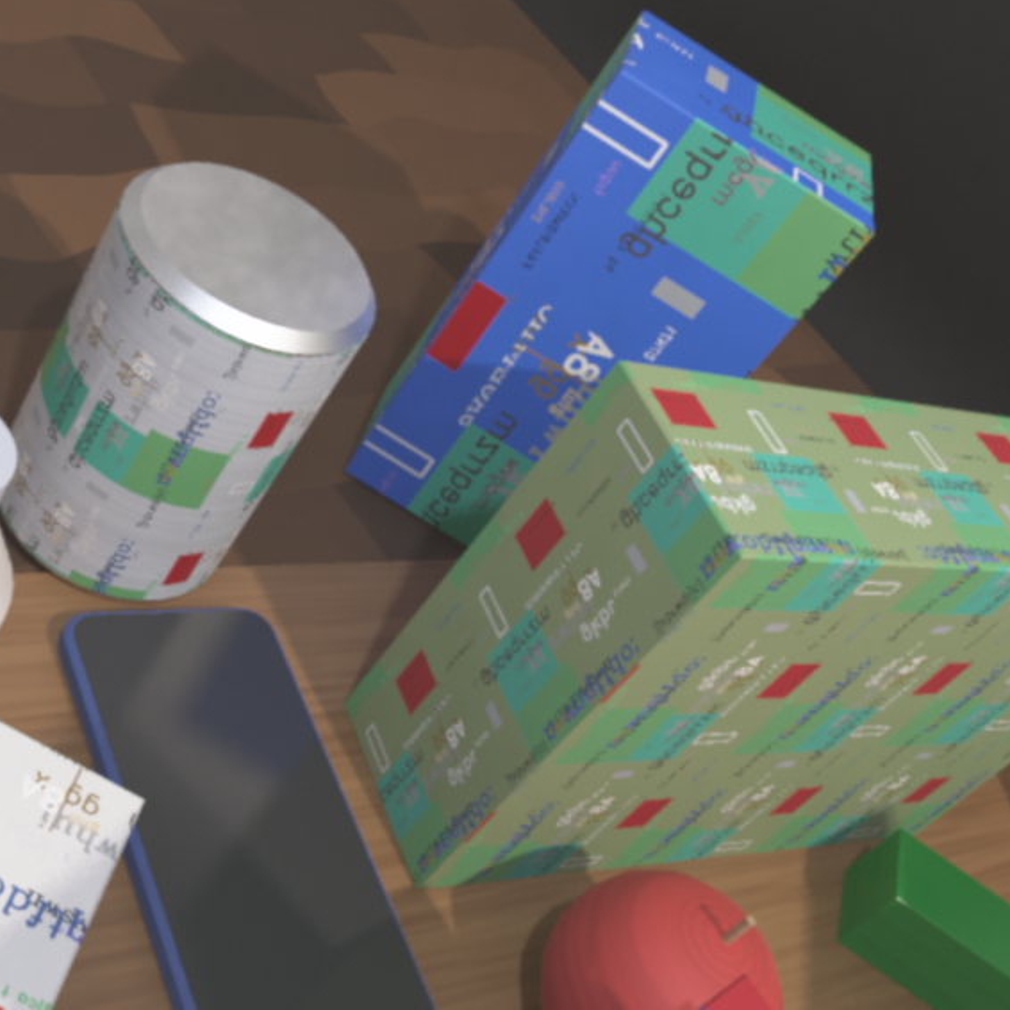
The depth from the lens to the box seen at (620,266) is 453 mm.
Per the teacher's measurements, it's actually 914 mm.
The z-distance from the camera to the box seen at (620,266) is 914 mm.
